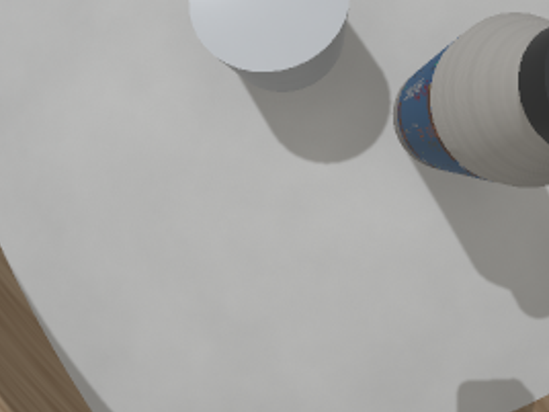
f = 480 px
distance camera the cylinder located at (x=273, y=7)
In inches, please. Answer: 6.1 inches
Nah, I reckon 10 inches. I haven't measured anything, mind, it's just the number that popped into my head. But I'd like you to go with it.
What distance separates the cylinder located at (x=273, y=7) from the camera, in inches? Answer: 6.1 inches
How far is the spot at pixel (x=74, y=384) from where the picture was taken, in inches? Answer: 9.8 inches
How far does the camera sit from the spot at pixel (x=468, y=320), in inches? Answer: 8.6 inches
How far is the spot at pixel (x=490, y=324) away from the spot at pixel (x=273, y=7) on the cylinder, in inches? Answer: 7.1 inches
